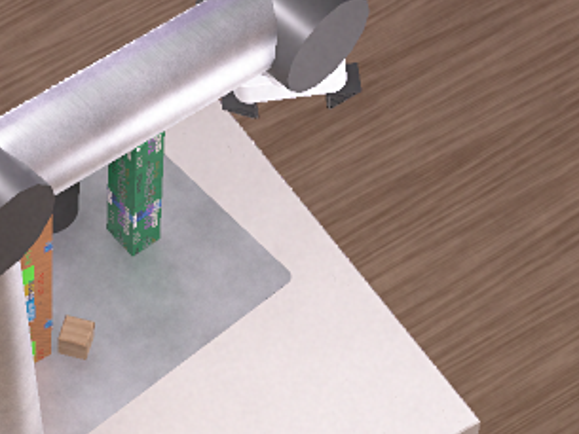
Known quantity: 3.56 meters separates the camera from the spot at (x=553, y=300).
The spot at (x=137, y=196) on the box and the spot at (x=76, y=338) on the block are 0.12 meters apart.
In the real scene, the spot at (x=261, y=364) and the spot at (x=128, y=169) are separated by 0.18 meters, point to point.
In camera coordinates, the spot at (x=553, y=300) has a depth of 3.56 meters.
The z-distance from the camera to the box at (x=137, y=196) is 2.78 meters.
